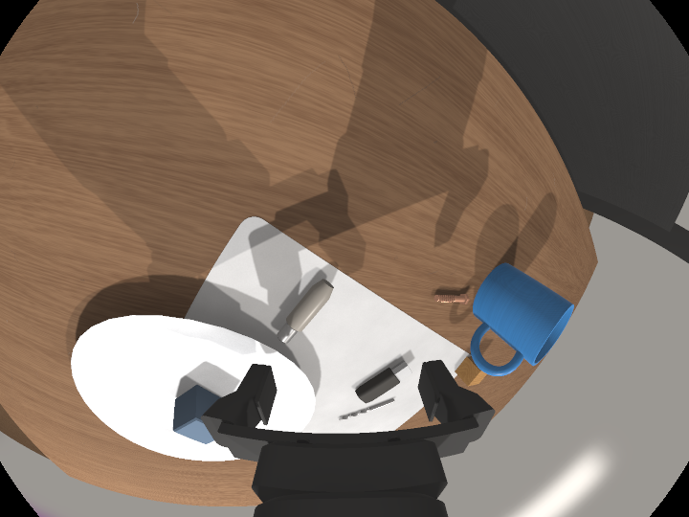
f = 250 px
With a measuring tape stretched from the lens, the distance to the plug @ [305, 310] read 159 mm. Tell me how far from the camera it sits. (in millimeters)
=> The plug @ [305, 310] has a depth from the camera of 159 mm.
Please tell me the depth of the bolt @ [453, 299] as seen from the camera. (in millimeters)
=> In camera coordinates, the bolt @ [453, 299] has a depth of 225 mm.
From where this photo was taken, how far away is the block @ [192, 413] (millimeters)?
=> The block @ [192, 413] is at a depth of 138 mm.
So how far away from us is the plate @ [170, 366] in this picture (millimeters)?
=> The camera sees the plate @ [170, 366] at a depth of 147 mm.
